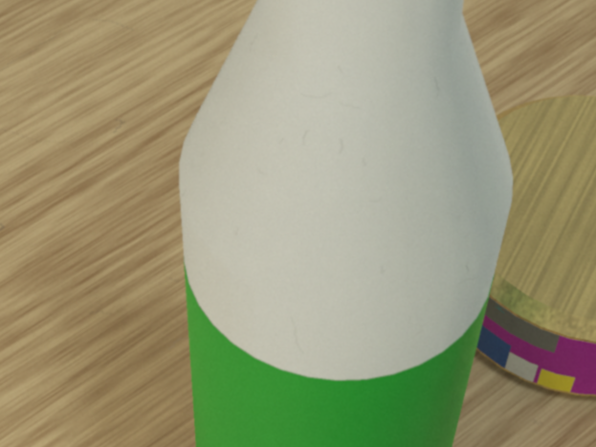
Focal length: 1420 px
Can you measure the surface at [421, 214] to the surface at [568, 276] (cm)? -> 14.9 cm.
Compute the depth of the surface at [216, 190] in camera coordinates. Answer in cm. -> 23.9 cm.
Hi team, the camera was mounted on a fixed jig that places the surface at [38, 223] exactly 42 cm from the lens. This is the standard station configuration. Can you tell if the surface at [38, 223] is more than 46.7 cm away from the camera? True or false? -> False.
